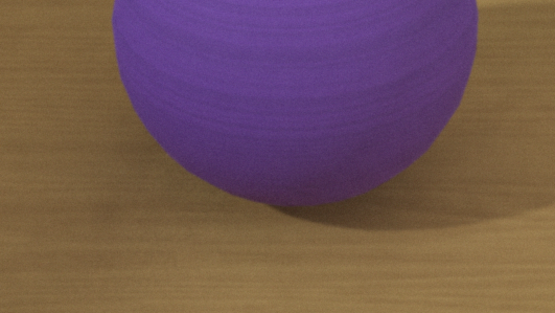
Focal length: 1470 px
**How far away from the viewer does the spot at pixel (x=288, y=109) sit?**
Looks like 241mm.

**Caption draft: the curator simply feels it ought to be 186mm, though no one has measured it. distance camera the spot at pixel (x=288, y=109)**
About 241mm from the camera.

